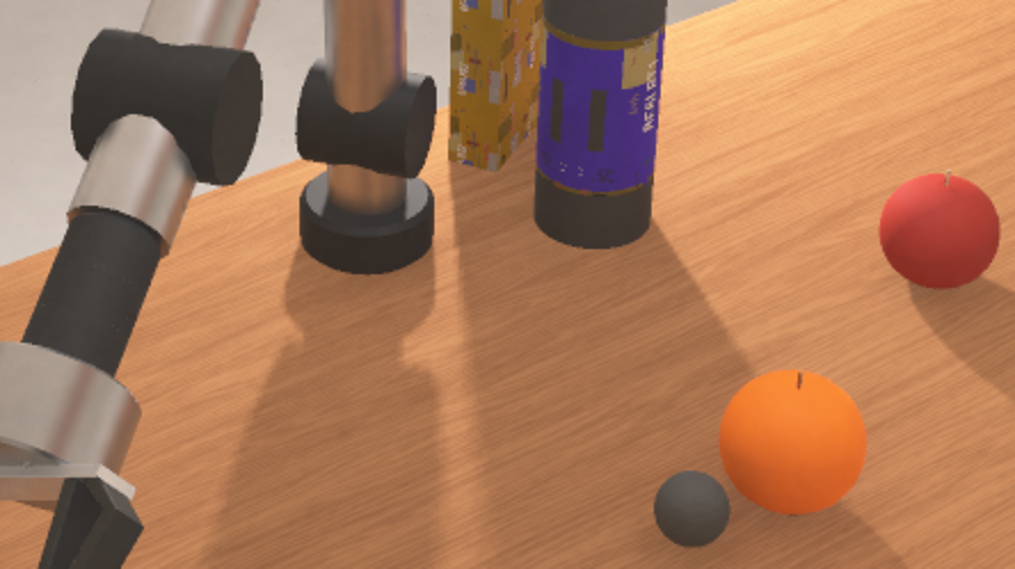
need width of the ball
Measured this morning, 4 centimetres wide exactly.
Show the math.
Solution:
Real span = 4.0 cm (your figure)
Answer: 4.0 cm
